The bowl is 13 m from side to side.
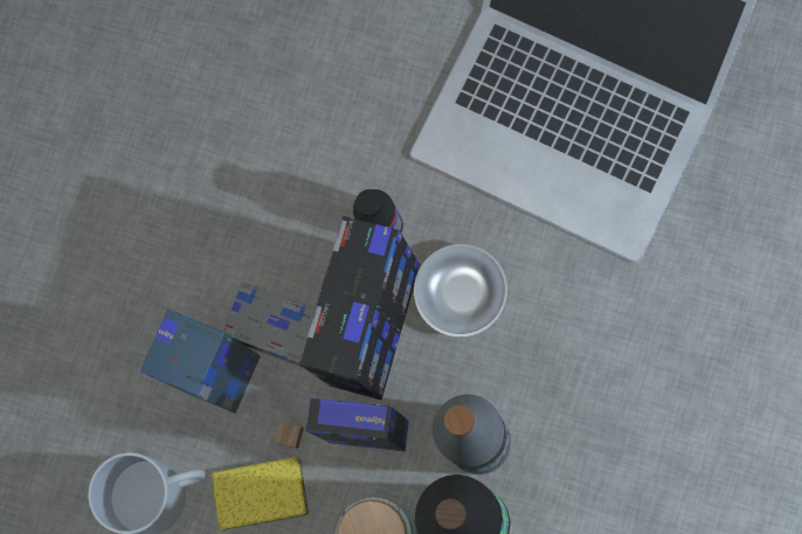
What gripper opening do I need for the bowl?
I think there's been a mix-up: it looks like 0.11 m, not 13 m.
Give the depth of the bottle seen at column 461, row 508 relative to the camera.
That's 1.9 m.
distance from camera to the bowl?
2.26 m, roughly.
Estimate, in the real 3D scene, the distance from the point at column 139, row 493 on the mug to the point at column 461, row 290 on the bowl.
The distance is about 0.45 m.
